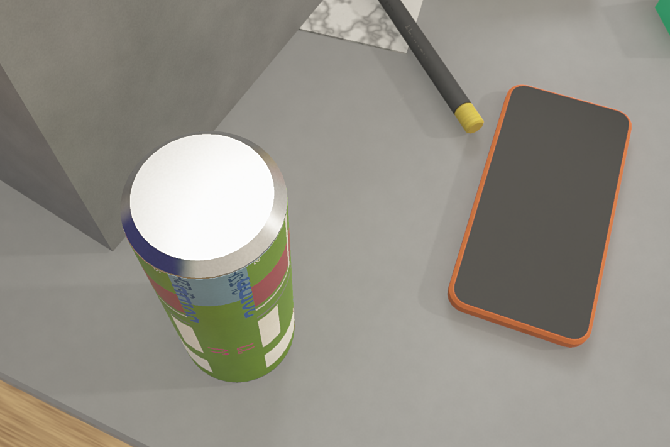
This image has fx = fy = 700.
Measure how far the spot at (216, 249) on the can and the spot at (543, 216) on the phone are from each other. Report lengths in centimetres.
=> Approx. 20.7 cm.
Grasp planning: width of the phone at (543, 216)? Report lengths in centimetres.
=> Approx. 6.8 cm.
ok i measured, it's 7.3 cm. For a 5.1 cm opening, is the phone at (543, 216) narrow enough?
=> No.
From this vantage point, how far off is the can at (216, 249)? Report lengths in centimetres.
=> Approx. 22.7 cm.
